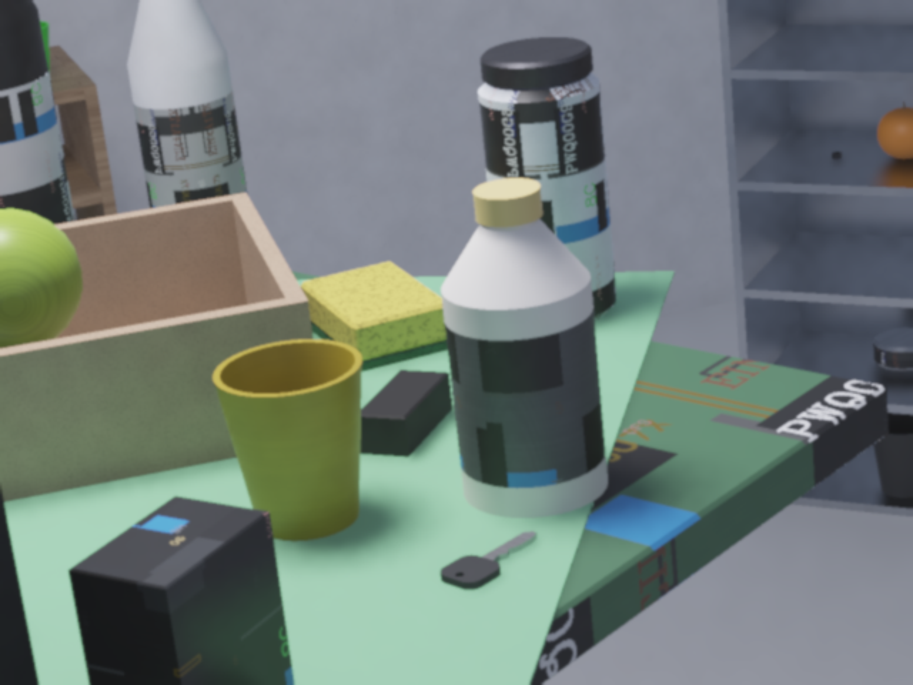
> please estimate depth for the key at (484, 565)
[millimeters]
~949 mm
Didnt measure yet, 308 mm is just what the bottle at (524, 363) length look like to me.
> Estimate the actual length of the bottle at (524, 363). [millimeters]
~152 mm
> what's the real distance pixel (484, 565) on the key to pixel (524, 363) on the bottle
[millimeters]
~91 mm
